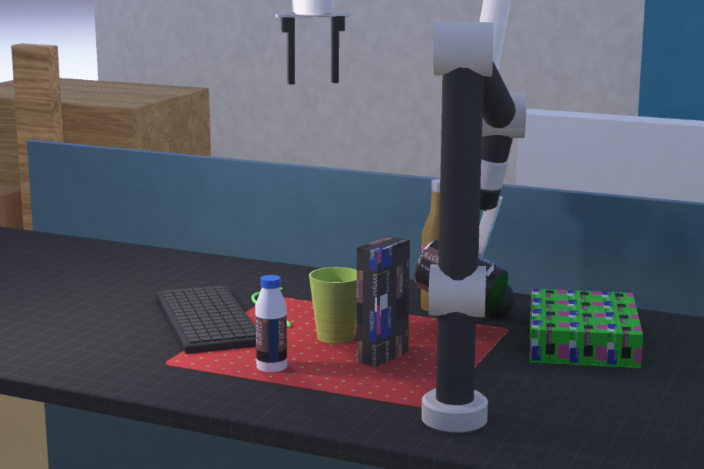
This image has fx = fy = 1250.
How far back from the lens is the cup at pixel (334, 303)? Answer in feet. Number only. 6.6
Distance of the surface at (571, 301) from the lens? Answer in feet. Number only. 6.9
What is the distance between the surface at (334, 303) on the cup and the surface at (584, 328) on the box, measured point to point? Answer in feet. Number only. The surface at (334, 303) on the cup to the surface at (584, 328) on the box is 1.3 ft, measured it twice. 1.3
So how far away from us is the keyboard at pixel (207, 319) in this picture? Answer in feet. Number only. 6.9
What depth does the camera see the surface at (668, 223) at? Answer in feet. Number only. 7.7
